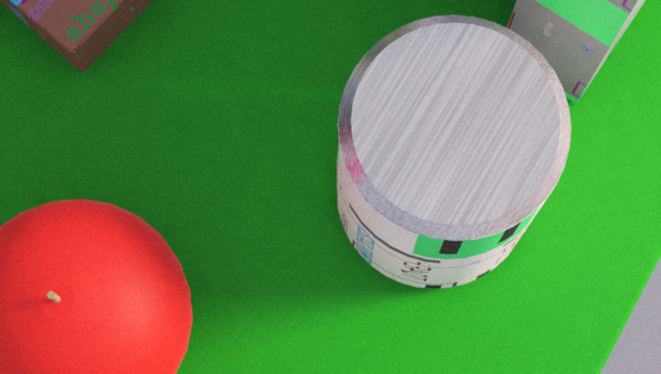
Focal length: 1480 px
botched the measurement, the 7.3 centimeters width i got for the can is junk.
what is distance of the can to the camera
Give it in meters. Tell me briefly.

Approximately 0.464m.

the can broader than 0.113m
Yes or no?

No

